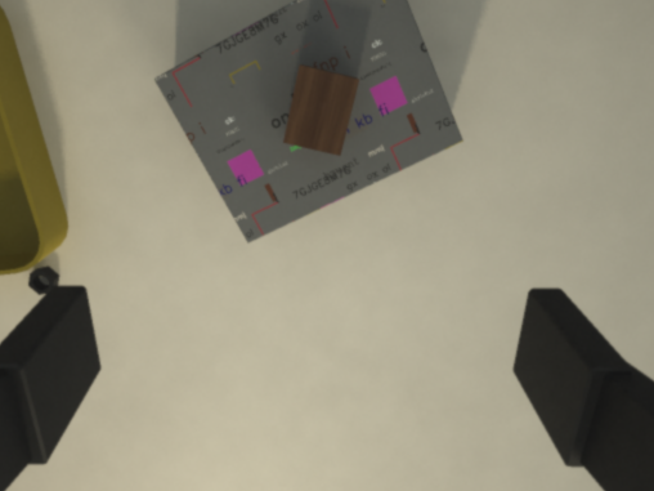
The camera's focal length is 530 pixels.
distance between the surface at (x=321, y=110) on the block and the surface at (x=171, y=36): 13 centimetres.
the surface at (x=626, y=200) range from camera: 41 centimetres.
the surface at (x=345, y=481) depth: 50 centimetres.
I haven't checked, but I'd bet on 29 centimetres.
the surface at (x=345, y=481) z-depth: 50 centimetres.
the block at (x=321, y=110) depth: 31 centimetres.
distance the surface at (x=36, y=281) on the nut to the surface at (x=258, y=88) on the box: 25 centimetres.
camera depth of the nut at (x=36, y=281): 42 centimetres.
